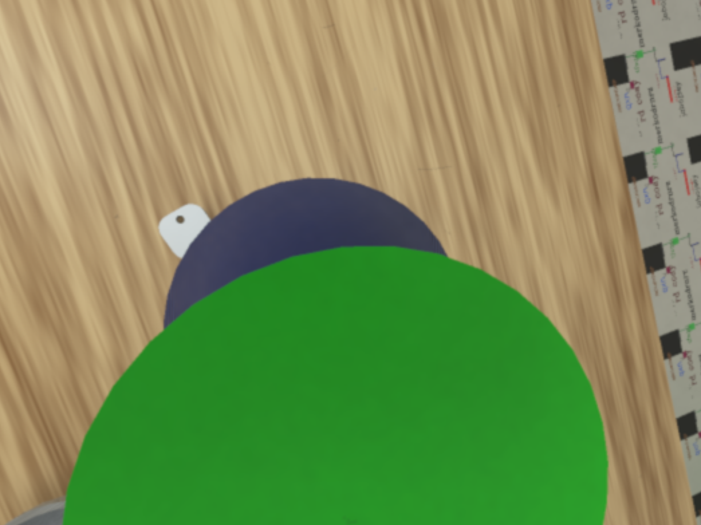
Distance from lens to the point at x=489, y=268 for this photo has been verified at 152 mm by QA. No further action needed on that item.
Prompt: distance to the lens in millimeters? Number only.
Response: 152

